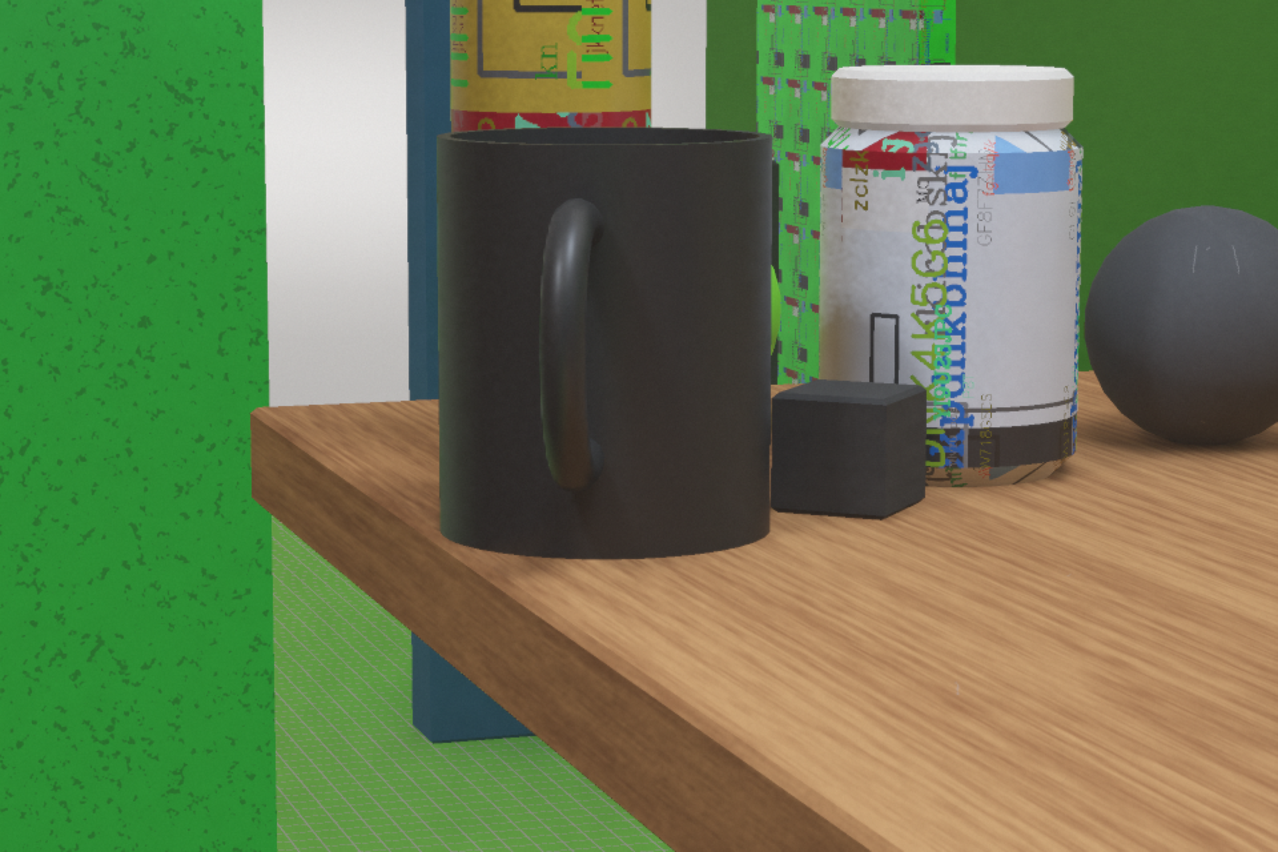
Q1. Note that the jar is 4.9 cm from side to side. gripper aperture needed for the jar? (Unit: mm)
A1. 49

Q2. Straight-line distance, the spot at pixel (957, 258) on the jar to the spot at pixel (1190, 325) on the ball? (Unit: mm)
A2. 62

